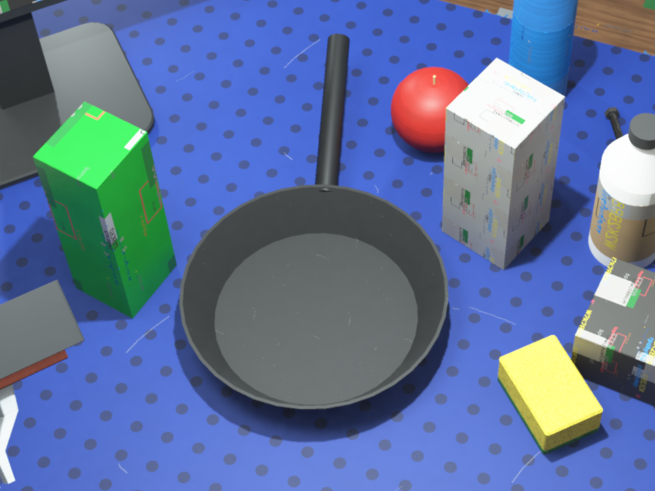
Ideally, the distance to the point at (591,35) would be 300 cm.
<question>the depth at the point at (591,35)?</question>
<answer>242 cm</answer>
